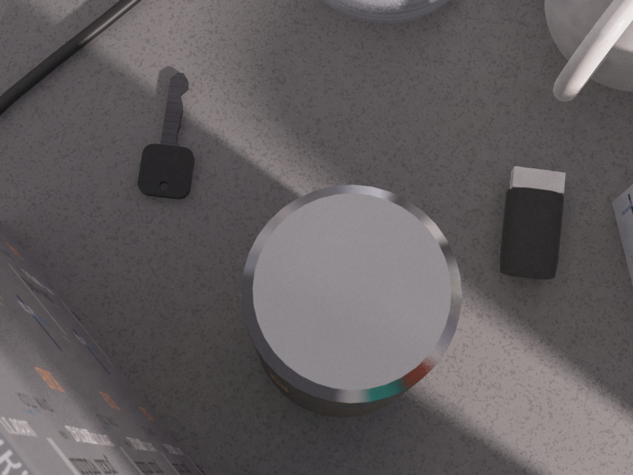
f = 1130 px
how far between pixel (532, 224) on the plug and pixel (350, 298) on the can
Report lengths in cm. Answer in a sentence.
They're about 13 cm apart.
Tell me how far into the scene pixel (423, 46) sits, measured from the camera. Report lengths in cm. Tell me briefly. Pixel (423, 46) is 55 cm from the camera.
From what you told me, 55 cm.
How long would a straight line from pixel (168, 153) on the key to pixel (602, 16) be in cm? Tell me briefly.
Straight line: 21 cm.
